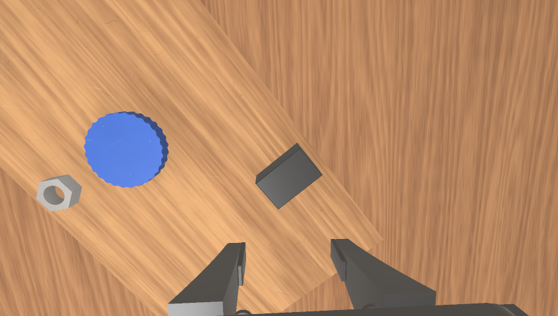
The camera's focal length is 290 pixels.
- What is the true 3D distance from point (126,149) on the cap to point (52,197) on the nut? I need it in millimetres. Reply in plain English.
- The vector from point (126,149) on the cap to point (52,197) on the nut has a length of 81 millimeters.
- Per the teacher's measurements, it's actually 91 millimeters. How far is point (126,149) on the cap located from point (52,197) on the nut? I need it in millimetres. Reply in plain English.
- The direct distance between point (126,149) on the cap and point (52,197) on the nut works out to 91 millimeters.
